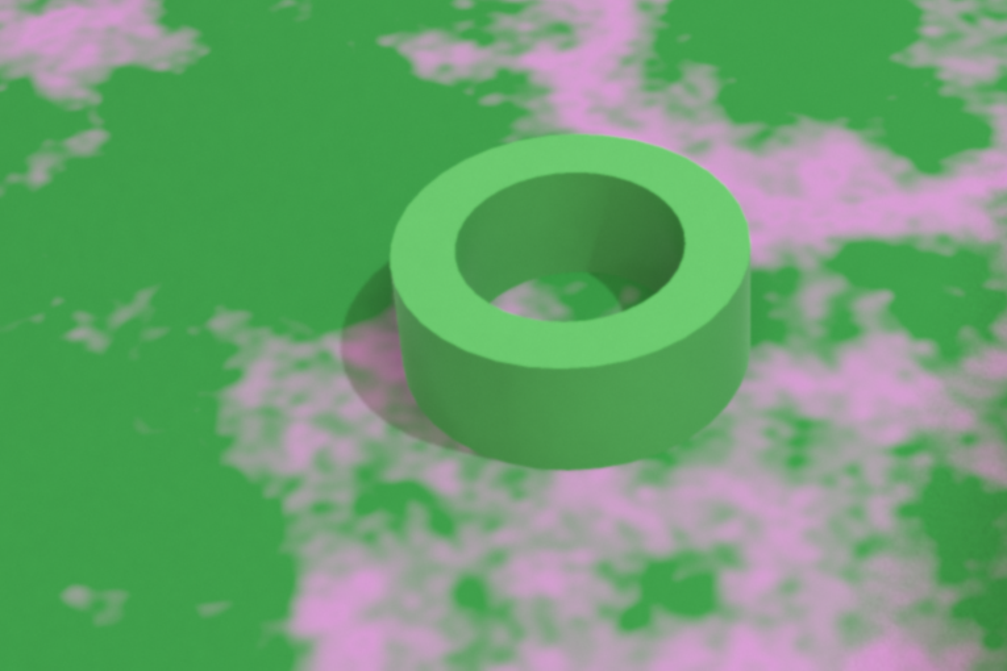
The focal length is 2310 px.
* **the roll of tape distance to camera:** 30cm
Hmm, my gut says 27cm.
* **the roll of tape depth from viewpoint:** 30cm
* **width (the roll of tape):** 5cm
